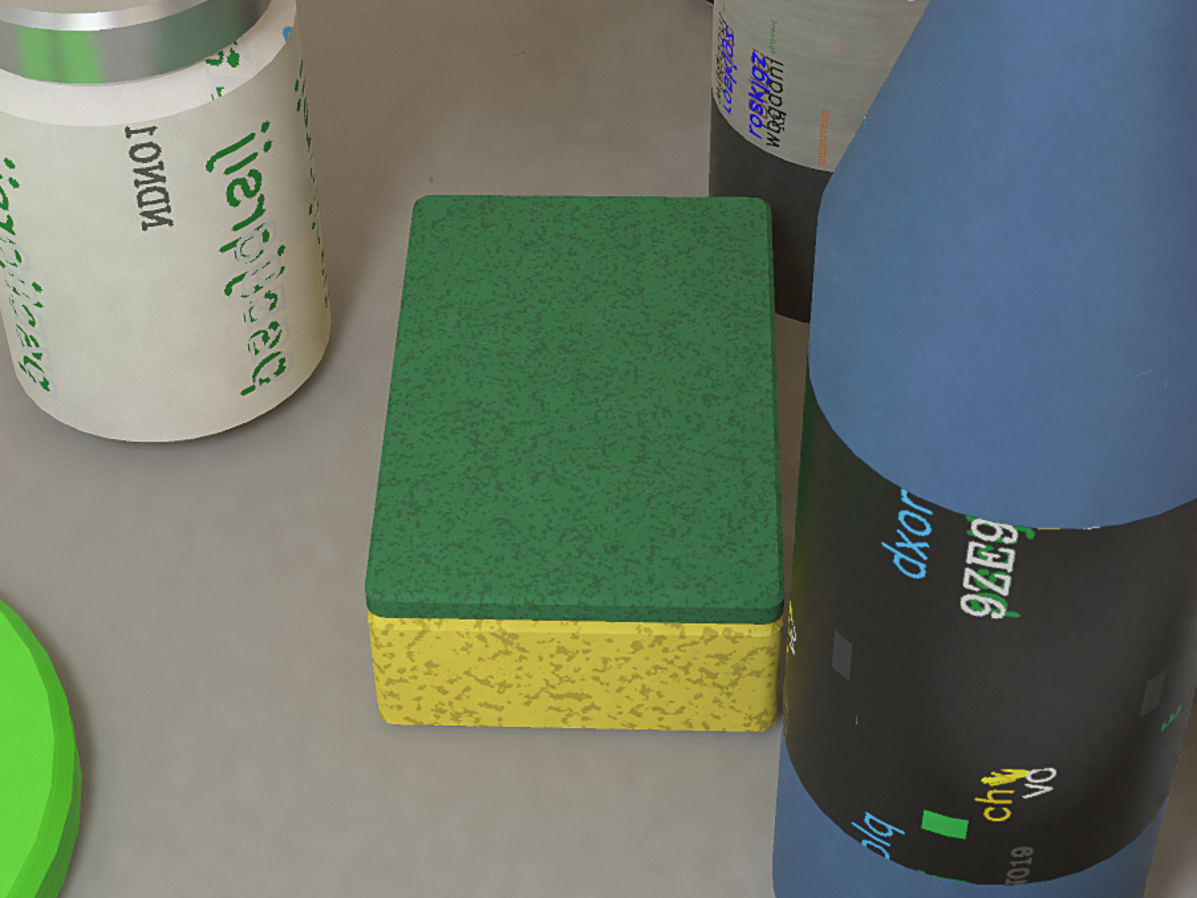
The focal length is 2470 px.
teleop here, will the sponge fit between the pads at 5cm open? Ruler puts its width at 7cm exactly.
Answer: No.
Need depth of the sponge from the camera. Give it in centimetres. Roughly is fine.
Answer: Roughly 43cm.
